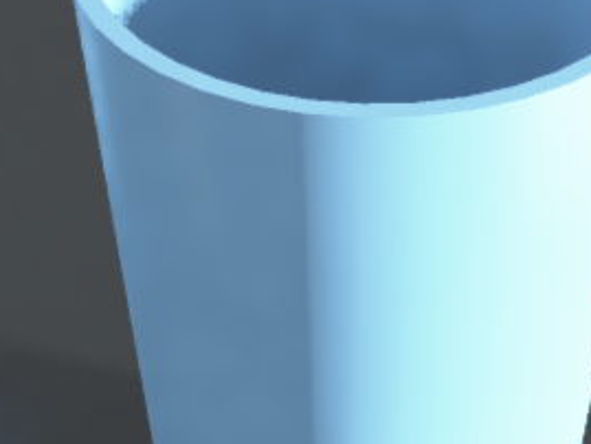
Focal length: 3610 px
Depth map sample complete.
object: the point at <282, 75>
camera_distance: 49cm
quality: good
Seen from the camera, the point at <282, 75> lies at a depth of 49cm.
